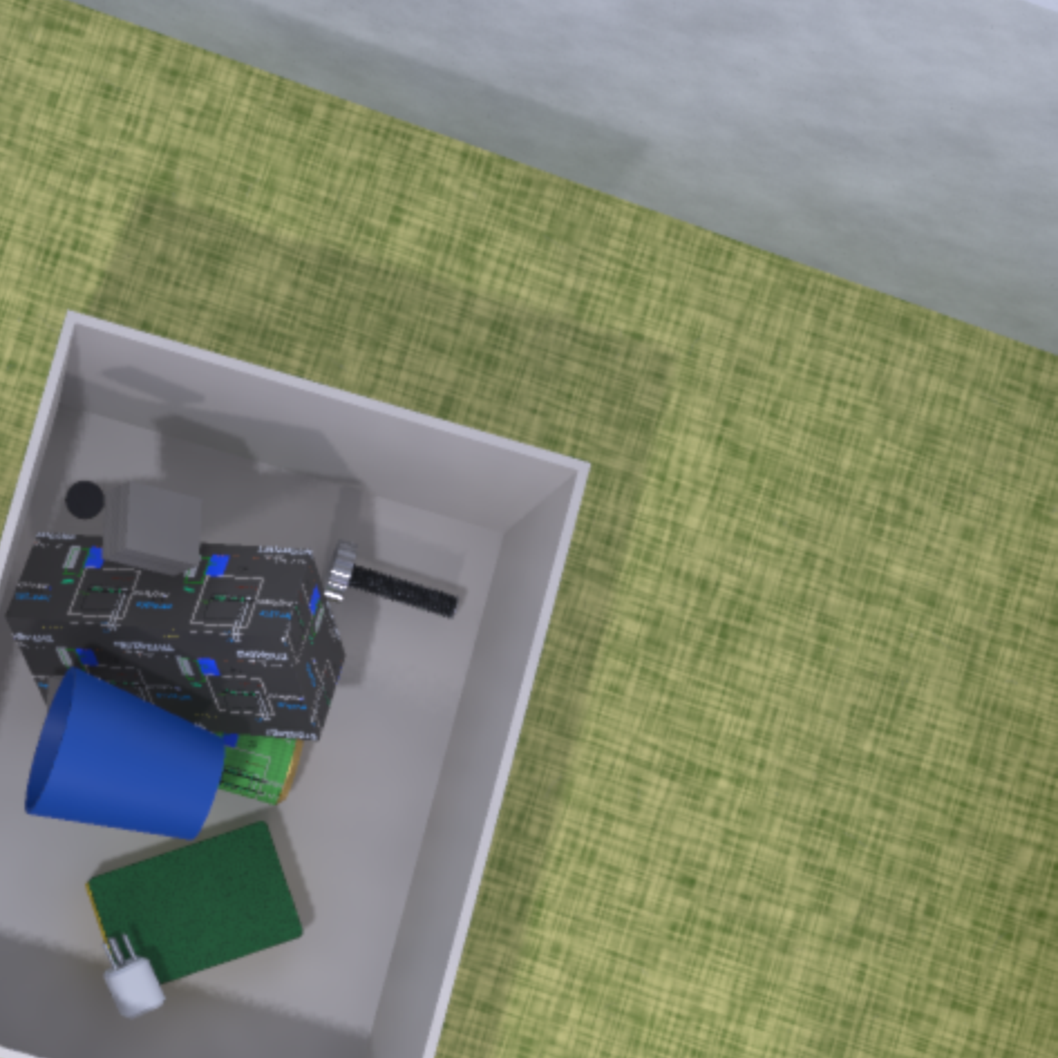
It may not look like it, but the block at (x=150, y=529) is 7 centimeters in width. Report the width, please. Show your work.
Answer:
True size ~ 7.0 cm (from the question)
So the width is 7.0 cm.
